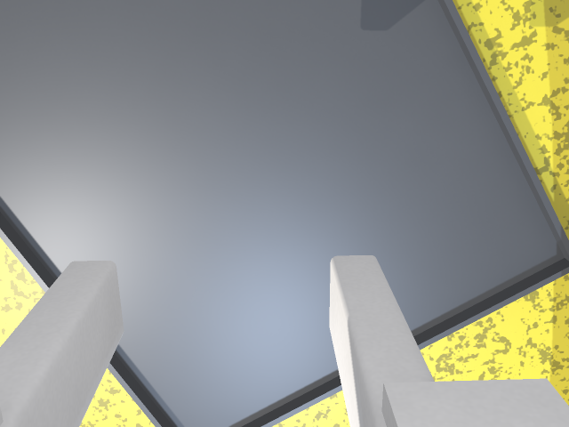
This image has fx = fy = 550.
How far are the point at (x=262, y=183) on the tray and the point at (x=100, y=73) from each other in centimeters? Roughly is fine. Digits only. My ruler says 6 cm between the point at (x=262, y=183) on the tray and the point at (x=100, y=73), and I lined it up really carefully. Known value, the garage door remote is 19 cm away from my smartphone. 6
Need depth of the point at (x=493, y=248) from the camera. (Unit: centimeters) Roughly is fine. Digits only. 19
